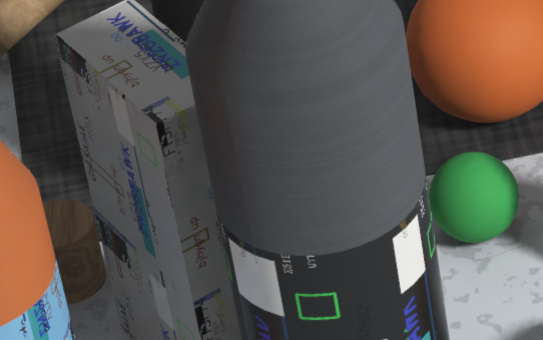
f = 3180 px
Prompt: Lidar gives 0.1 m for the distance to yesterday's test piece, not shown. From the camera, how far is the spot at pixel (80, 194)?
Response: 1.58 m.

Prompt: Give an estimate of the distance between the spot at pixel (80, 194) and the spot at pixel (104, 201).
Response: 0.15 m.

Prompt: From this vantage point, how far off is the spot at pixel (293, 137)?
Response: 1.25 m.

